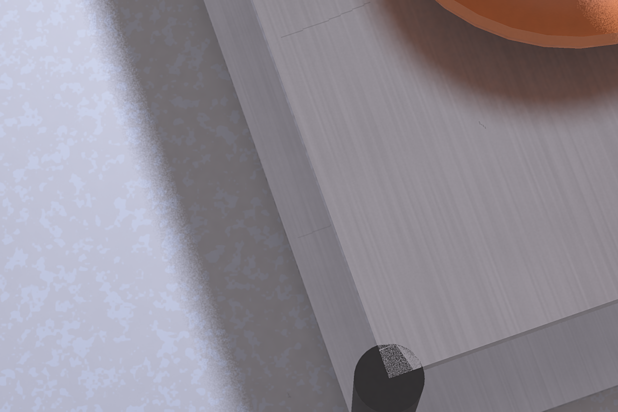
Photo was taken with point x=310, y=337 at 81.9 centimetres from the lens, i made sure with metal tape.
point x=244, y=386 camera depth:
81.4 centimetres
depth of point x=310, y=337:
81.9 centimetres
